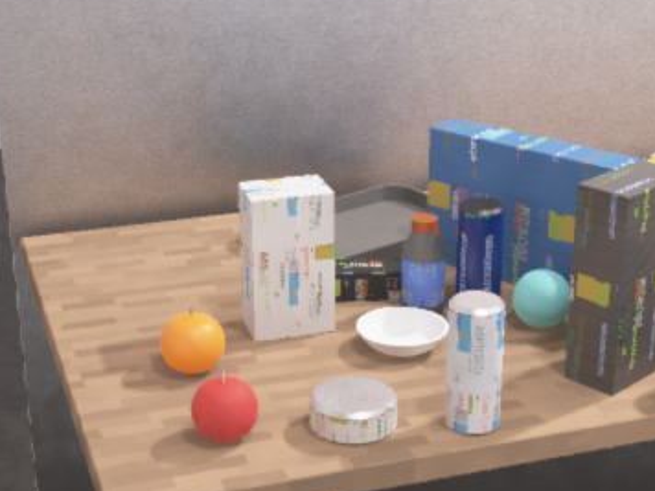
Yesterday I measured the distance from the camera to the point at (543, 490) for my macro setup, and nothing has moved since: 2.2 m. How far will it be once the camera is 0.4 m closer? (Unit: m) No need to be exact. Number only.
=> 1.8
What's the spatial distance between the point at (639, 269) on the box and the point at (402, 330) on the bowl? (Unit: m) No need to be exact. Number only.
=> 0.3
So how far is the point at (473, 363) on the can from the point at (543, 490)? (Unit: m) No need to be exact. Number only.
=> 1
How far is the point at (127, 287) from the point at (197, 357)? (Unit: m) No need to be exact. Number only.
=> 0.3
